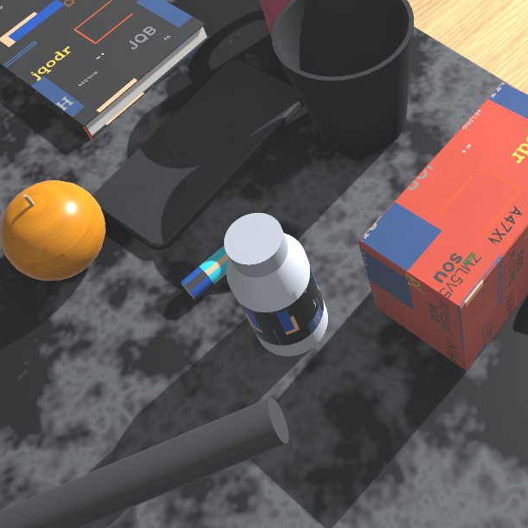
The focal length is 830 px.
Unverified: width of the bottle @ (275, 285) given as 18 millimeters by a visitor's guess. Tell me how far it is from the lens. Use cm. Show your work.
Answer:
Actual size ≈ 4.1 cm
Opposite edges: (238, 302), (310, 265)
Size in the image = √((310 - 238)² + (302 - 265)²) = 81 px
Depth = focal length · actual size / size in the image = 830 · 4.1 / 81 = 42.0 cm
